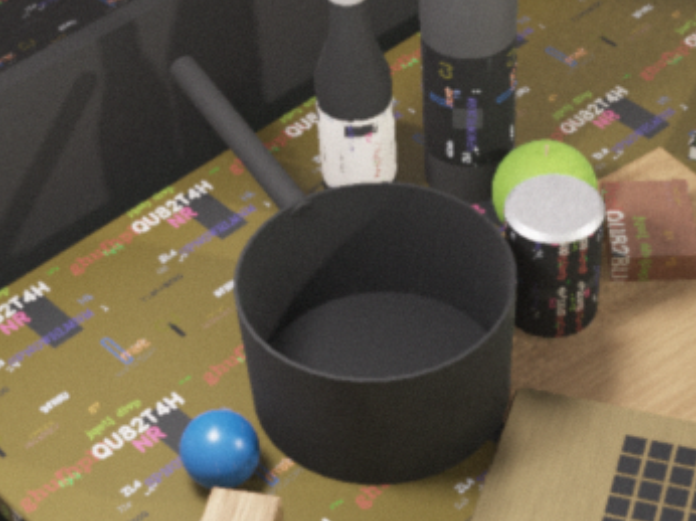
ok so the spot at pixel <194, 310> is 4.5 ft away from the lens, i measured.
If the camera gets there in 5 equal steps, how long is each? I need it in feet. Going by the figure you gave, it's 0.9 ft.
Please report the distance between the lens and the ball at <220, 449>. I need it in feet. 3.9 ft from the camera.
